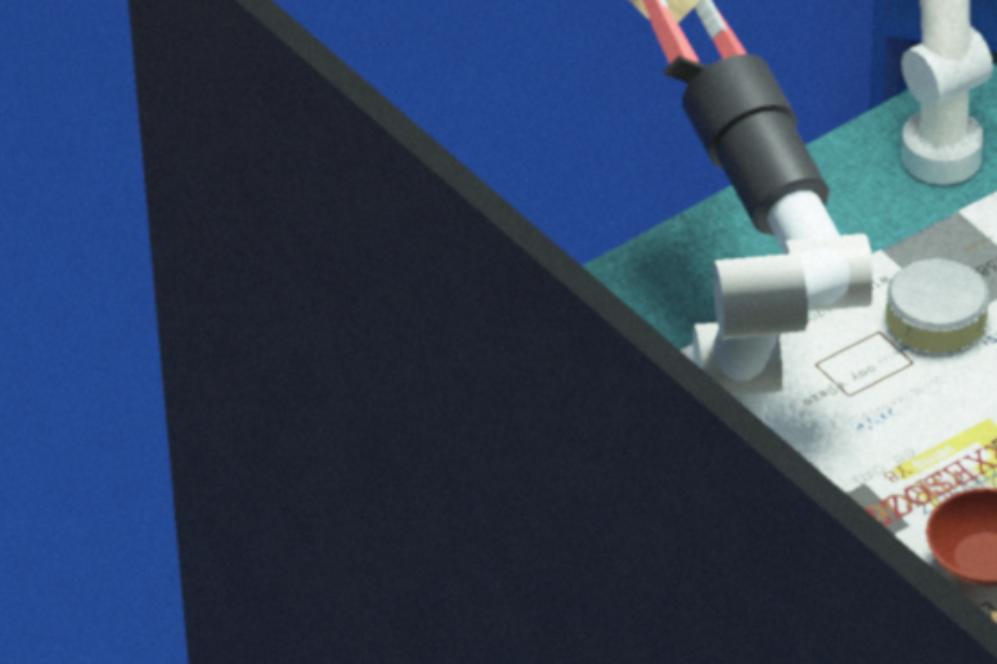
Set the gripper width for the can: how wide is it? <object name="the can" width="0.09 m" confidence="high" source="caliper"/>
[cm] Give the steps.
Actual span ~ 9.0 cm (your figure)
No estimate is needed, so the answer is 9.0 cm.
